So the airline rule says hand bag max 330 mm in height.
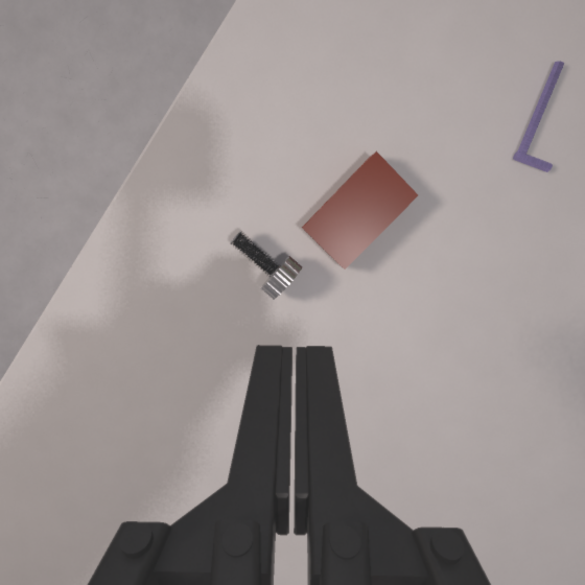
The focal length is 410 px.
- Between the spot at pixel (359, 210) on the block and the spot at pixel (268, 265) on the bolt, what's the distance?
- 56 mm or so.
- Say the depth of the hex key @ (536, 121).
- About 217 mm from the camera.
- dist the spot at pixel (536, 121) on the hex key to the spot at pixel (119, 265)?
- I'd say 241 mm.
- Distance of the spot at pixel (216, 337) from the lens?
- Estimated at 239 mm.
